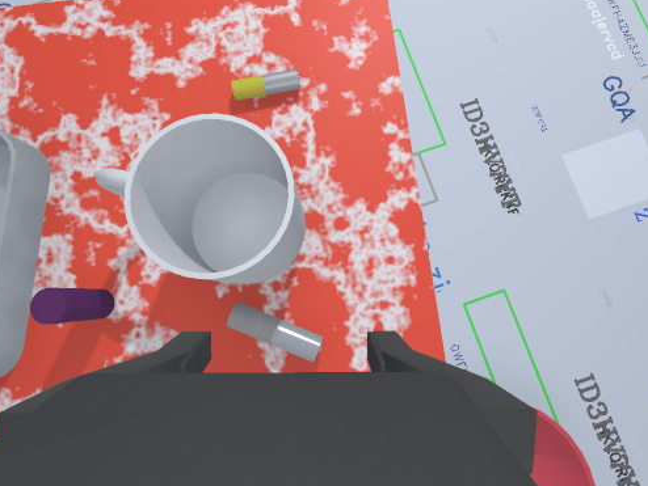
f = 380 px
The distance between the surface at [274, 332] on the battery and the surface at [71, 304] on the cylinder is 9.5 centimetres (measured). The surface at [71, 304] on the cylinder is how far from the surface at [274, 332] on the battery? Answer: 9.5 centimetres
